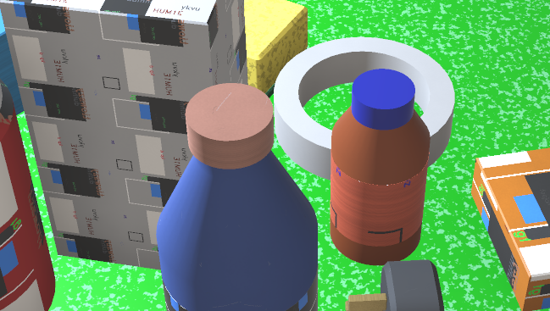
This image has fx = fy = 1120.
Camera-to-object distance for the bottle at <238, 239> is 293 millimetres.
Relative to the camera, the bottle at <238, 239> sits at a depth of 293 millimetres.
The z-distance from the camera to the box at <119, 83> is 371 millimetres.
